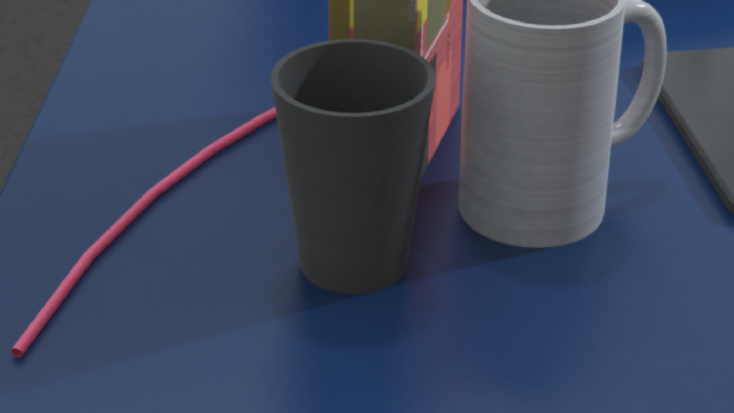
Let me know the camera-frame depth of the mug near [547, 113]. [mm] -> 652
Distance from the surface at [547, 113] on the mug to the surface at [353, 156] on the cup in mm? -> 93
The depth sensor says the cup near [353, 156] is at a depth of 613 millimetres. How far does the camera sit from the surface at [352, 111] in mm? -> 669
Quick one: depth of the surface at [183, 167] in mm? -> 737
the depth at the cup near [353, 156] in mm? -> 613
